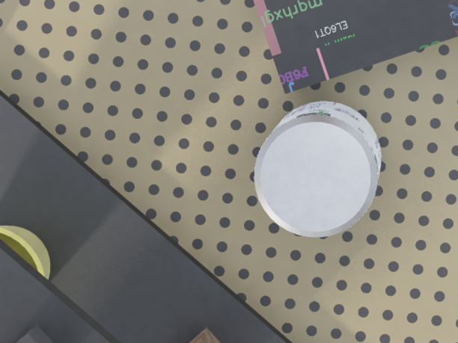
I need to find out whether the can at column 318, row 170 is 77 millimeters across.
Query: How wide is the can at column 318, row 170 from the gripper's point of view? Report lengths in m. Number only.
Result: 0.073
